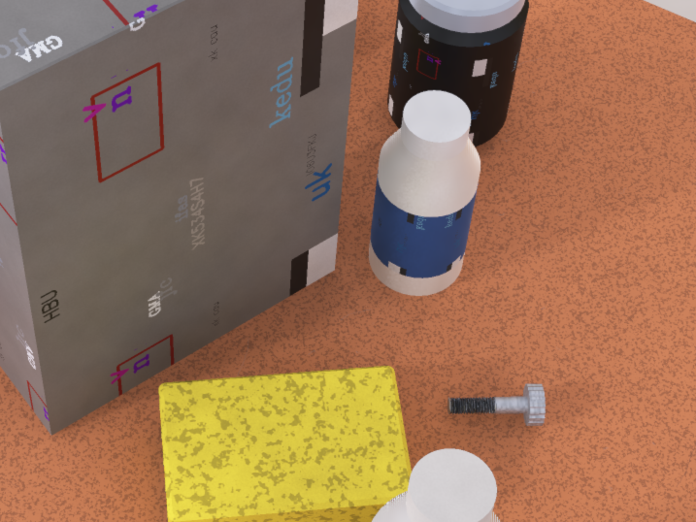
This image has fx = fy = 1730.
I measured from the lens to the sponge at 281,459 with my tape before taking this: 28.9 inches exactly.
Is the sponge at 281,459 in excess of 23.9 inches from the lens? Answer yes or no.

yes

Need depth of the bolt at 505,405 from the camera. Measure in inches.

30.9 inches

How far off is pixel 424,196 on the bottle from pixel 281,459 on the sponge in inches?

5.3 inches

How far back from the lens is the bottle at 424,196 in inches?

30.4 inches

